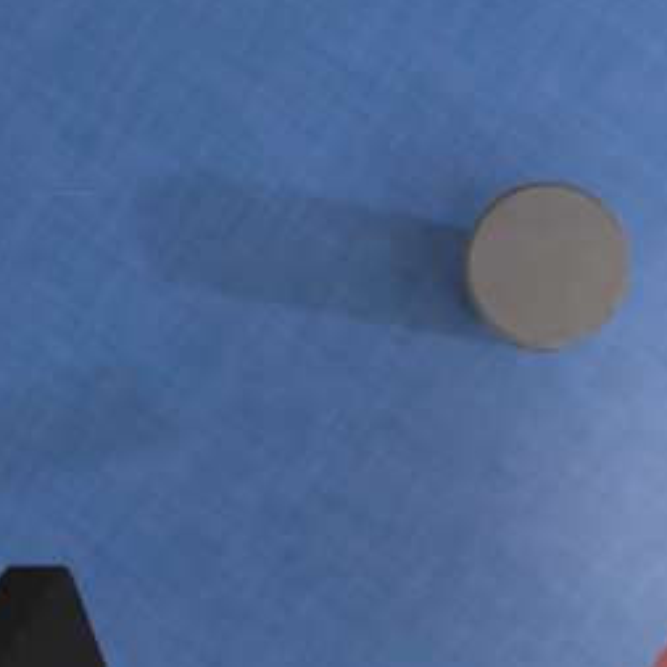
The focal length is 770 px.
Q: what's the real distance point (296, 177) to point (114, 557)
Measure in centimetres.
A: 12.7
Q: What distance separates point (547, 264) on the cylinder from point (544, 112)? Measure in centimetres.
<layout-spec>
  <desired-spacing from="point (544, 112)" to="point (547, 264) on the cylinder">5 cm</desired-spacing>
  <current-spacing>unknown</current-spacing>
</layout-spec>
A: 10
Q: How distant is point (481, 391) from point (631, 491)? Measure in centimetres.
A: 5.3
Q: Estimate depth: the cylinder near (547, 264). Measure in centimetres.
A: 13.5
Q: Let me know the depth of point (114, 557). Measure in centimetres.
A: 24.8
